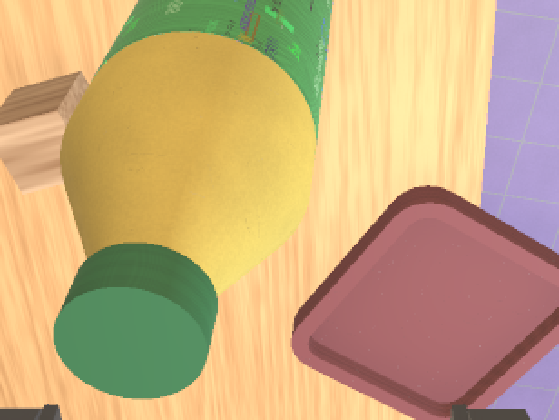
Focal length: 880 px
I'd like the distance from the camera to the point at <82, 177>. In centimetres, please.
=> 20.4 cm
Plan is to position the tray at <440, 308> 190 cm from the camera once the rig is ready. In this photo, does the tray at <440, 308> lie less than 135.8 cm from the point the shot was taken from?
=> yes
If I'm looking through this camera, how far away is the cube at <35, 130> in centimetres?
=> 34 cm
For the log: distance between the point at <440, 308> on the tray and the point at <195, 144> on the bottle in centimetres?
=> 24.3 cm
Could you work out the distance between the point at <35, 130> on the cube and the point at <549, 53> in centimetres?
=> 19.9 cm
